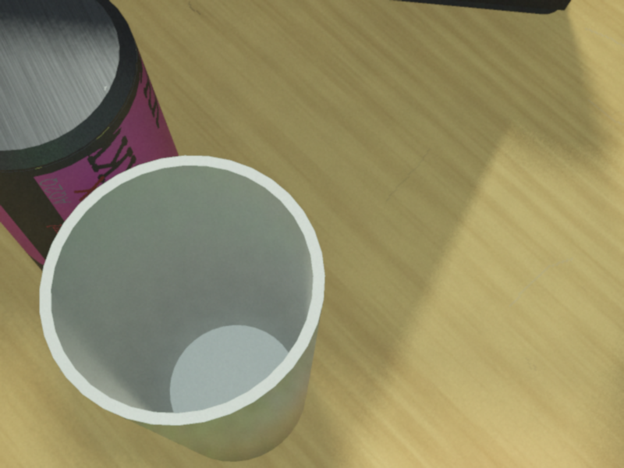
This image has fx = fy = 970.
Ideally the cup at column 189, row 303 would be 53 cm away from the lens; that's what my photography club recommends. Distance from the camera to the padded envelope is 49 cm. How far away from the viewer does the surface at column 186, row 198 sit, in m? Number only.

0.288

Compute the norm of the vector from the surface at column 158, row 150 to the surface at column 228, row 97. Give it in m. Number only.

0.106

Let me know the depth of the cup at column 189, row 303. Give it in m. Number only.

0.343

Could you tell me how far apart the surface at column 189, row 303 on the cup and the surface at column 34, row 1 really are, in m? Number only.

0.116

